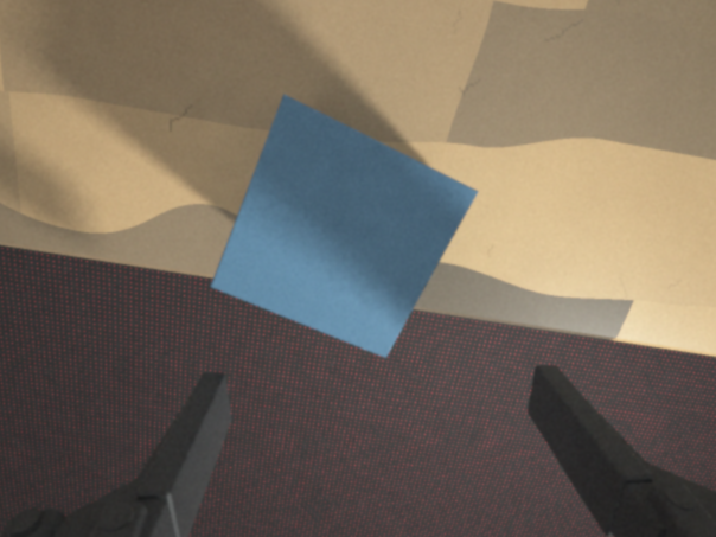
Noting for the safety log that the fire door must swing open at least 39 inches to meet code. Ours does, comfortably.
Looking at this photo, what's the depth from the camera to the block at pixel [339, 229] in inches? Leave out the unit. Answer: 4
